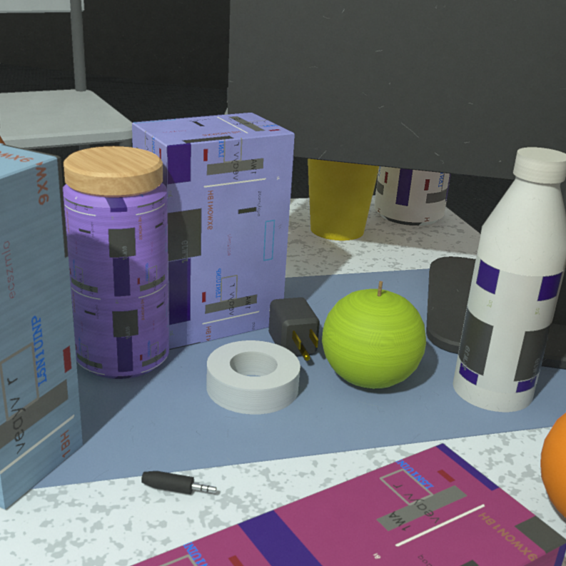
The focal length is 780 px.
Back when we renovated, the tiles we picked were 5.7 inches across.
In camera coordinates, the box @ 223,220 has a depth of 21.2 inches.
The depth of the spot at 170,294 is 21.3 inches.
